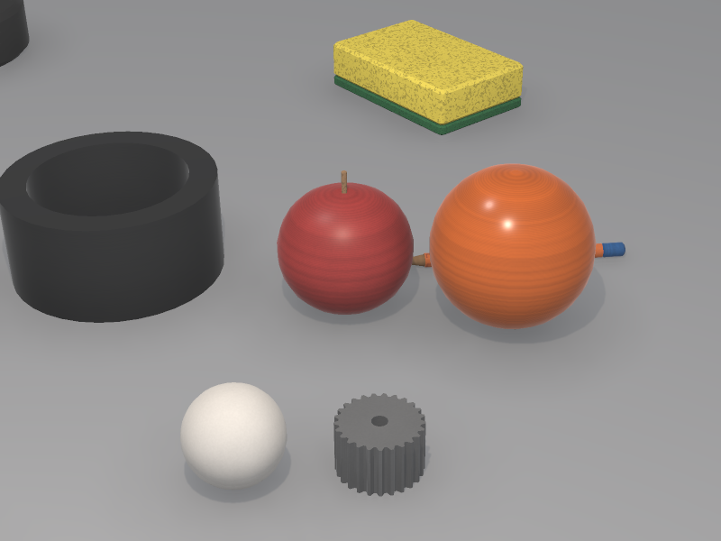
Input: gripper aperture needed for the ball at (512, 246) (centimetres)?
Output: 7.1 cm
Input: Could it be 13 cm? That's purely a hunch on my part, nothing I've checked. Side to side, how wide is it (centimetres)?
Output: 7.1 cm
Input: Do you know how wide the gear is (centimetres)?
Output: 3.4 cm
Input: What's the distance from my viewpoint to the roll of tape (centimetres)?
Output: 54.9 cm
